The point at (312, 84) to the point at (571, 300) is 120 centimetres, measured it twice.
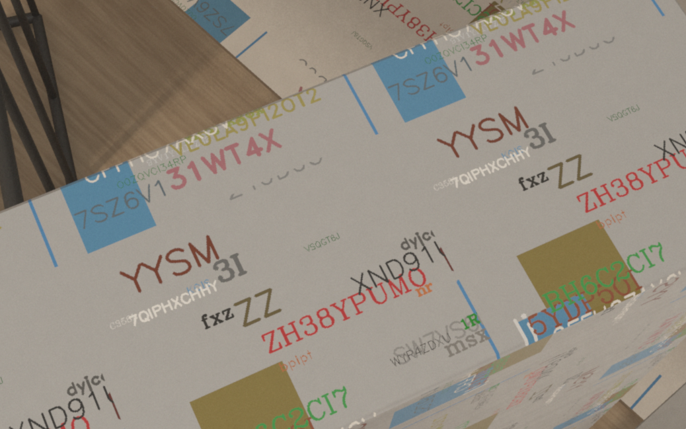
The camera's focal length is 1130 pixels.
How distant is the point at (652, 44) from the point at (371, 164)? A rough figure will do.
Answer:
5 centimetres
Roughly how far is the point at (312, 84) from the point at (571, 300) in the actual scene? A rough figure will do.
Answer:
Straight line: 120 centimetres.
